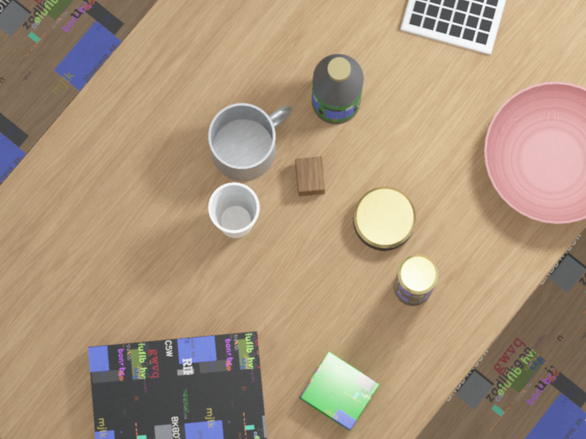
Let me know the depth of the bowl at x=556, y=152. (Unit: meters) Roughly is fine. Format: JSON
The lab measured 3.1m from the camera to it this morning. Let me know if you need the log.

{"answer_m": 3.1}

